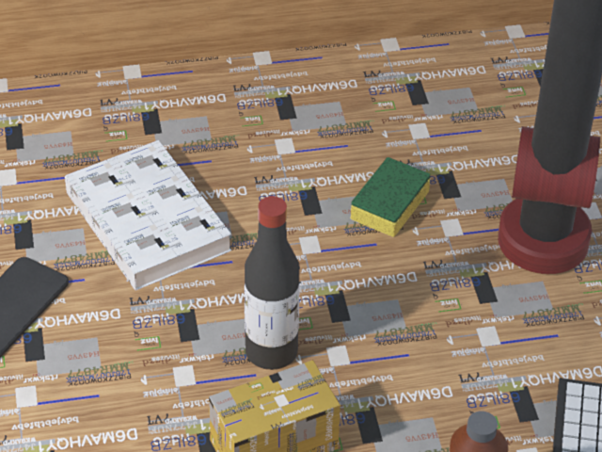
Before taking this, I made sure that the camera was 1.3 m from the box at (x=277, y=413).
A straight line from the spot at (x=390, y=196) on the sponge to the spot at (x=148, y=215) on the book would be 0.22 m long.
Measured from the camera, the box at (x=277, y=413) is 1.3 m away.
